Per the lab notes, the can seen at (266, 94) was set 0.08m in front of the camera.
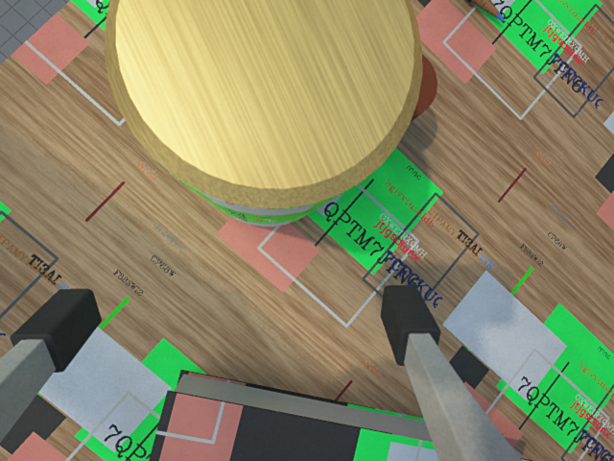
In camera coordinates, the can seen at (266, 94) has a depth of 0.08m.
